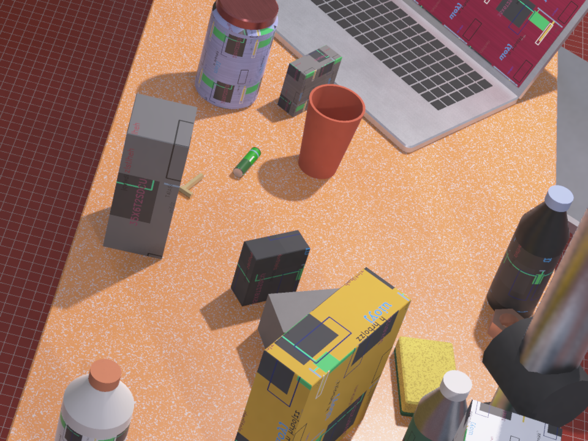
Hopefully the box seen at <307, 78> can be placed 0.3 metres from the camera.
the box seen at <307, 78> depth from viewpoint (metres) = 2.09
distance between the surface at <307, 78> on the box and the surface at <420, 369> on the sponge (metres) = 0.45
